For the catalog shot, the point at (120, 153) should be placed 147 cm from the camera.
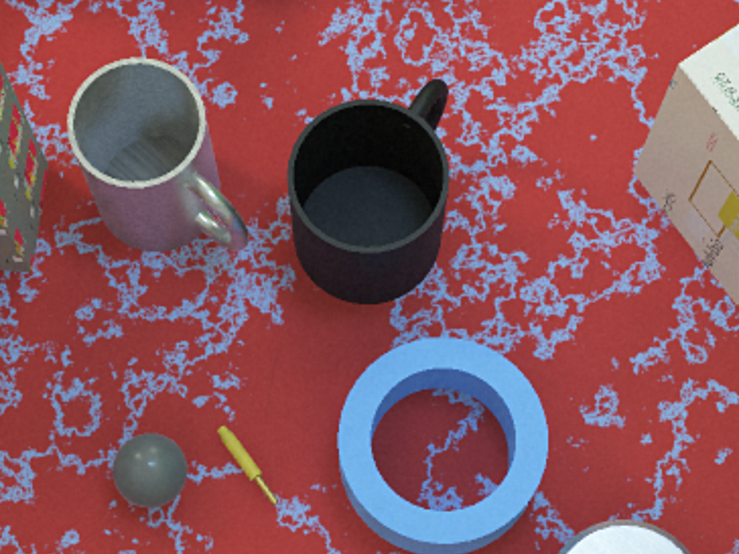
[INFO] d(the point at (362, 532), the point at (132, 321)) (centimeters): 17
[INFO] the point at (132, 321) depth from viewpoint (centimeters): 107
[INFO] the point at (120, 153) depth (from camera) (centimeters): 109
